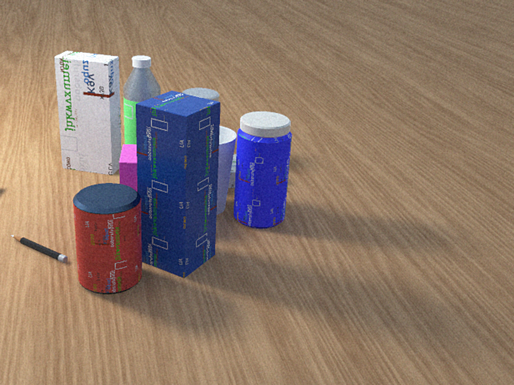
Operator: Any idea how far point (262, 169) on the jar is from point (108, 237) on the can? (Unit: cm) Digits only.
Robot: 24.2
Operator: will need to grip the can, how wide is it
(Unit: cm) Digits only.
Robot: 7.1
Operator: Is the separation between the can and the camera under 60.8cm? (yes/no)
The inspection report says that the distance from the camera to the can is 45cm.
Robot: Yes
